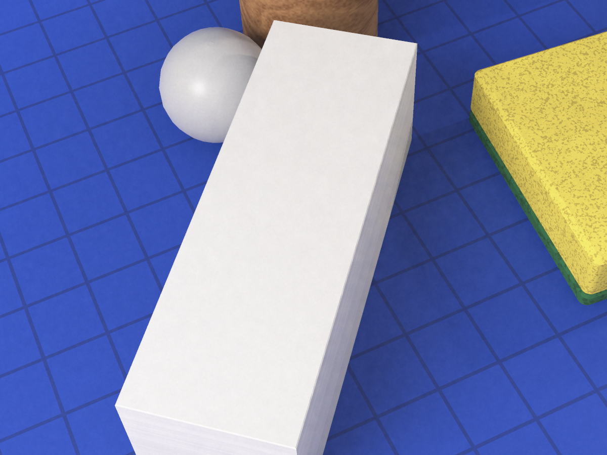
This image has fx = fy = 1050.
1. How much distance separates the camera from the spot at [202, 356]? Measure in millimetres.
roughly 292 millimeters
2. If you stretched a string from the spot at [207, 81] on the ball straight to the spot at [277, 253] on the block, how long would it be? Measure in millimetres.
roughly 89 millimeters
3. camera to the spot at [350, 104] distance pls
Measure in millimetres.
roughly 344 millimeters
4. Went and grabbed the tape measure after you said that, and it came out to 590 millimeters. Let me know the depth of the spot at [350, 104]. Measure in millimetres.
590 millimeters
